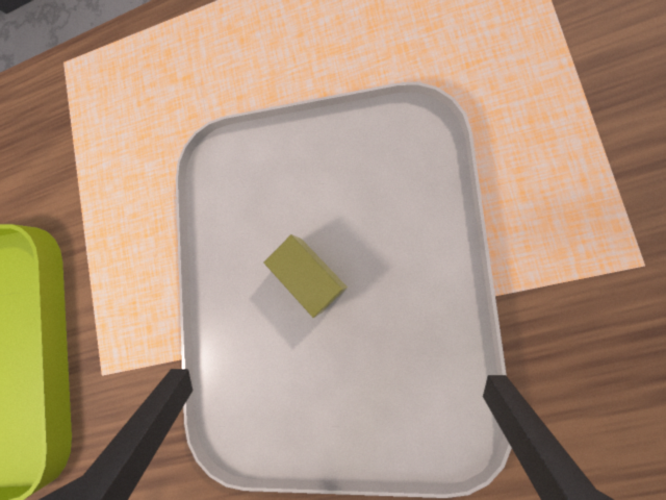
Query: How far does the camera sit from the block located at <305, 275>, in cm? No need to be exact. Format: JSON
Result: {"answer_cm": 18}
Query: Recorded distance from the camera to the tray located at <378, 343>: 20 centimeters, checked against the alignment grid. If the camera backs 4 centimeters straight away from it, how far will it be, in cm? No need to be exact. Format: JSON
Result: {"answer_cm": 24}
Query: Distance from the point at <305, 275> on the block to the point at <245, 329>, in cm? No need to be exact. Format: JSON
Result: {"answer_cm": 7}
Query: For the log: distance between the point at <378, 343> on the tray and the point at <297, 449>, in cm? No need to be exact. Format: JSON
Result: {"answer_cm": 10}
